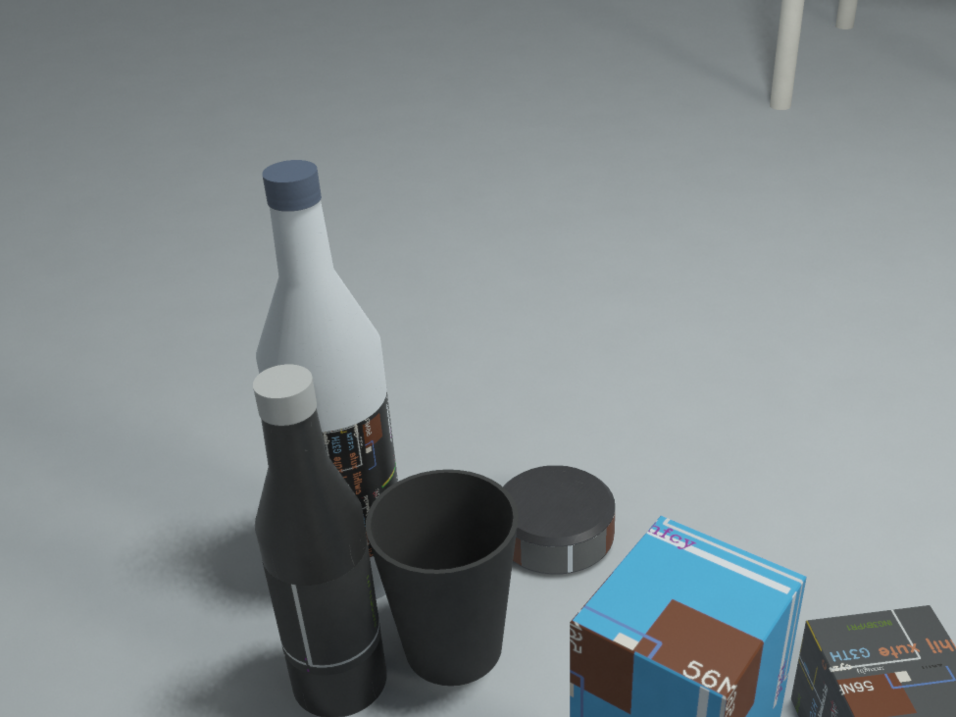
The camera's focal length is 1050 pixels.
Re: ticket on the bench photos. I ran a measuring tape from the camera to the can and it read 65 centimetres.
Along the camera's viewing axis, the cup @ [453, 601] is 53.7 centimetres out.
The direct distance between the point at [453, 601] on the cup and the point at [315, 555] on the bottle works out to 7.8 centimetres.
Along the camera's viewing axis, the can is 65 centimetres out.
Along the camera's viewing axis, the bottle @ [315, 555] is 50.4 centimetres out.
